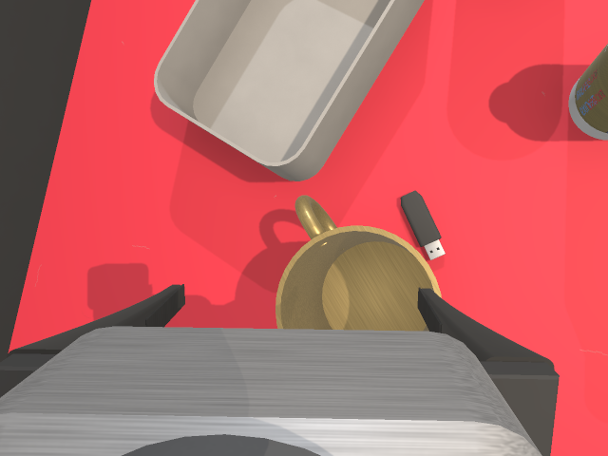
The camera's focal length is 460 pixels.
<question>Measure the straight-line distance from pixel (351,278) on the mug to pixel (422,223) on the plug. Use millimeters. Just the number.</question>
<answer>69</answer>
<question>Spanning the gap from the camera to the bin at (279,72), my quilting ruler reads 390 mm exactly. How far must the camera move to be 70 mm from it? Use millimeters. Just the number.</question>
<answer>320</answer>
